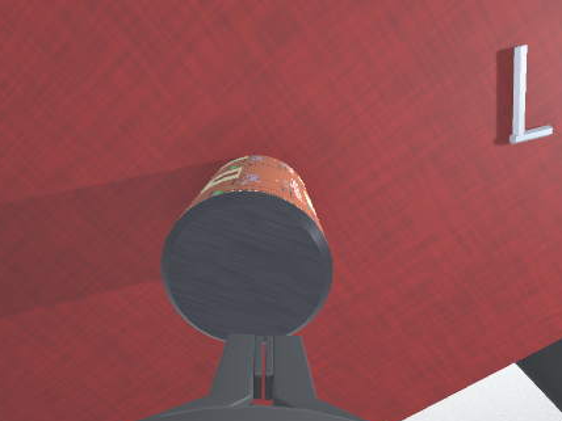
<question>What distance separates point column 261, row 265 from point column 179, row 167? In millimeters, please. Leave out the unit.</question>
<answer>127</answer>
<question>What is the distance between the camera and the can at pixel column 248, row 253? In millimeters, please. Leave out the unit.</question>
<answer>135</answer>
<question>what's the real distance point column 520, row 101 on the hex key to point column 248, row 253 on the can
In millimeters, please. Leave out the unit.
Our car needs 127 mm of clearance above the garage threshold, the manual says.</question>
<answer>202</answer>
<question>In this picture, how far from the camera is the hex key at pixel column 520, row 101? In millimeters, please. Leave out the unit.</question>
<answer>223</answer>
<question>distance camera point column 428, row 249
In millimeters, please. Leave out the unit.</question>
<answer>257</answer>
